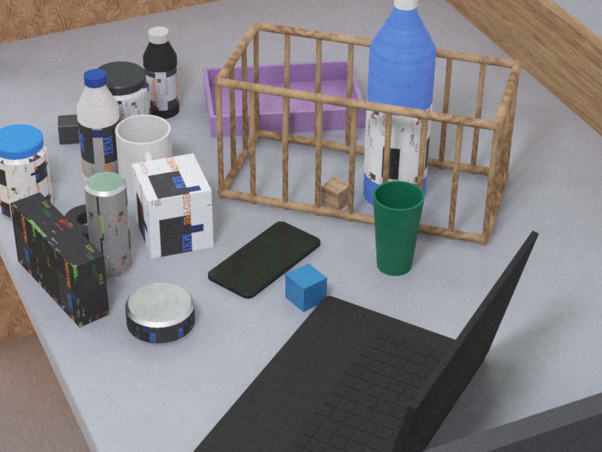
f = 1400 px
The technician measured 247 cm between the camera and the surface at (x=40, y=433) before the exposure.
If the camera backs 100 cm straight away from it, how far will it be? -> 347 cm
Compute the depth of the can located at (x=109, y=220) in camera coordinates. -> around 177 cm
